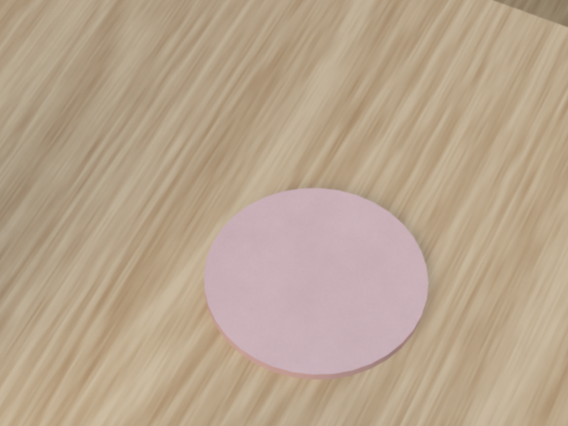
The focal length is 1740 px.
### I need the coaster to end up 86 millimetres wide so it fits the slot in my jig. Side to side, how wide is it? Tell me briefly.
Roughly 90 millimetres.

